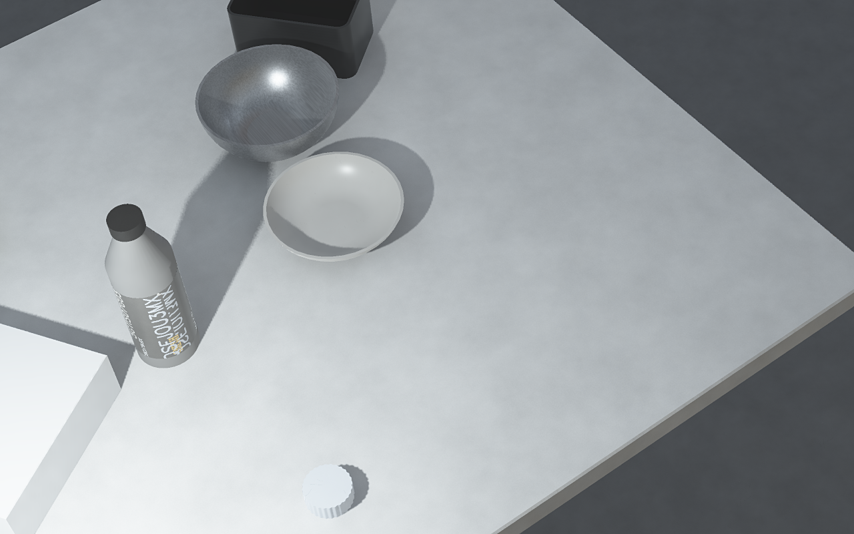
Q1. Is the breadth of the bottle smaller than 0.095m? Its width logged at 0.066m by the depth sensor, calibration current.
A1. yes

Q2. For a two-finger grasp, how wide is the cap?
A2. 0.048m wide.

